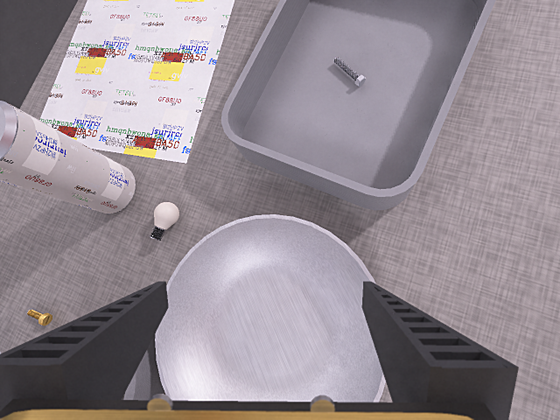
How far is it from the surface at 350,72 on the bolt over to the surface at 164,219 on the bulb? 226 mm
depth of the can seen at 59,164 246 mm
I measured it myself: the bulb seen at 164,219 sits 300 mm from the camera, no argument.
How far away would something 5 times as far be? 1500 mm
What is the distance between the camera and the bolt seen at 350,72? 308 mm
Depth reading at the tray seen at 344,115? 307 mm
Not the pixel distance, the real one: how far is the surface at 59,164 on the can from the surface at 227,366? 211 mm
